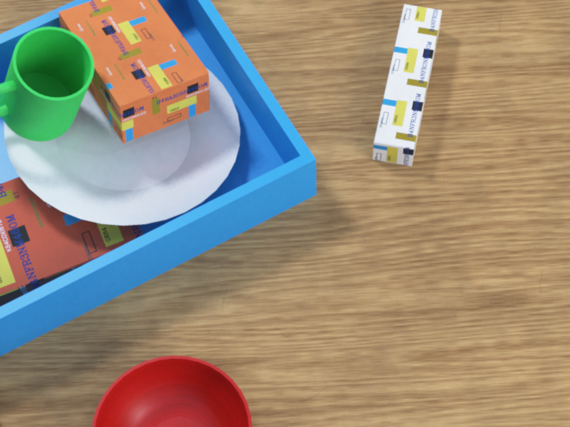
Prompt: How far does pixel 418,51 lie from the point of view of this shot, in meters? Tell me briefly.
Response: The depth of pixel 418,51 is 1.35 m.

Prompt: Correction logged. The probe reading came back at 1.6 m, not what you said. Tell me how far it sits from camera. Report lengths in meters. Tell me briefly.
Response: The depth of pixel 418,51 is 1.6 m.

